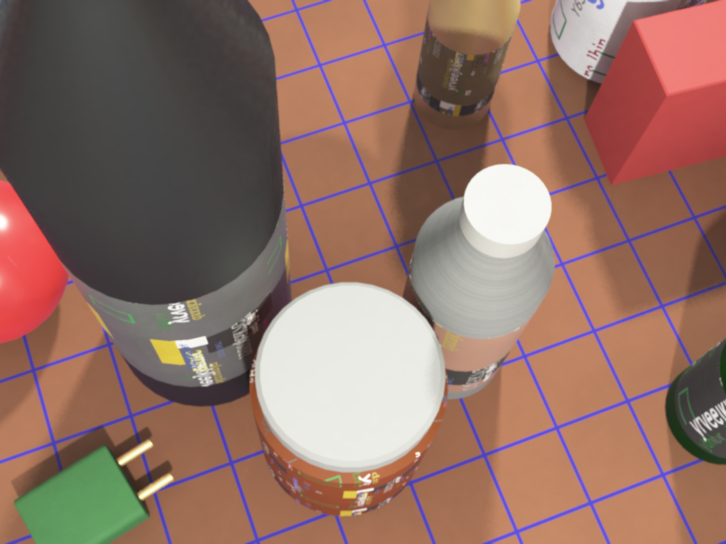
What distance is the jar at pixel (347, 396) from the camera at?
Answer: 0.377 metres.
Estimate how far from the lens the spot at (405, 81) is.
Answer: 0.566 metres.
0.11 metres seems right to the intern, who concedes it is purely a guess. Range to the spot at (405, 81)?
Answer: 0.566 metres.
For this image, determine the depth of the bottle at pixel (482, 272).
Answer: 0.371 metres.
